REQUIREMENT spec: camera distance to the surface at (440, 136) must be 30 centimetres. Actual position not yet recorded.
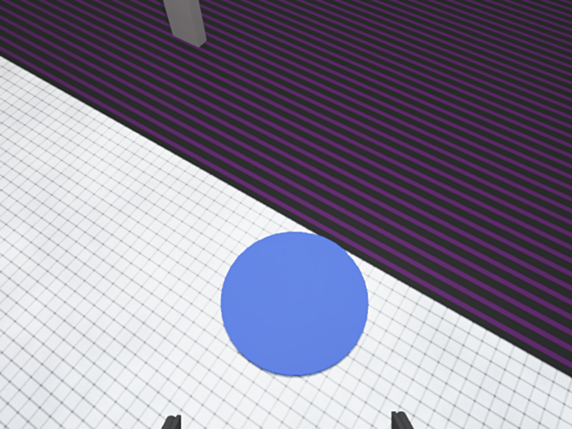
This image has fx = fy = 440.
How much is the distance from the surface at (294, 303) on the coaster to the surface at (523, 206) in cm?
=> ~115.1 centimetres
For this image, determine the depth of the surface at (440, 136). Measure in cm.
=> The camera is 136.9 centimetres from the surface at (440, 136).
